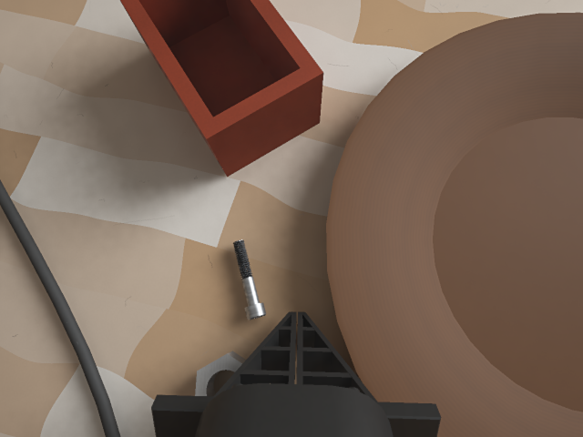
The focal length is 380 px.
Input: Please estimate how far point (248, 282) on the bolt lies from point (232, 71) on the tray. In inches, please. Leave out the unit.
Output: 4.7
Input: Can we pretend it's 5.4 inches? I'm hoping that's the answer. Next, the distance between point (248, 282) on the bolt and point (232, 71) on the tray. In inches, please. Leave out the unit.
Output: 4.7
